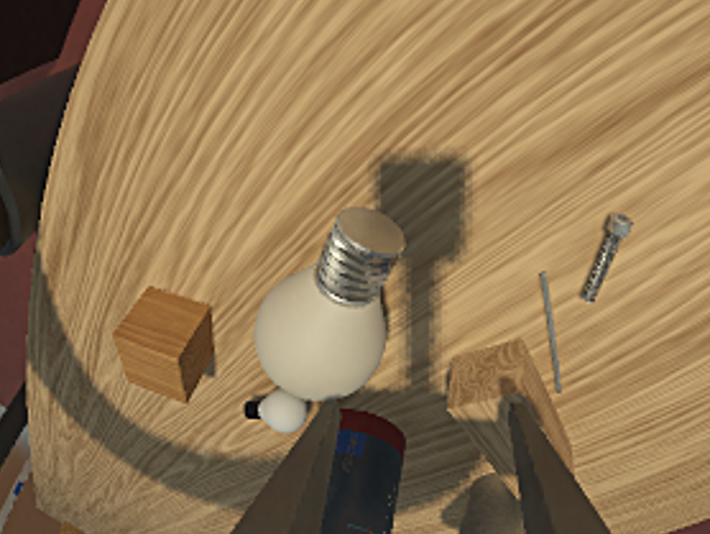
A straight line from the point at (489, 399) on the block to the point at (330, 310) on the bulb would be 8.3 cm long.
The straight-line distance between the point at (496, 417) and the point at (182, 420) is 25.4 cm.
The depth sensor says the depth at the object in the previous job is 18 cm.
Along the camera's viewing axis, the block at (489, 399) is 18 cm out.
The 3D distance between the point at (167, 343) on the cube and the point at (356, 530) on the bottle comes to 13.6 cm.
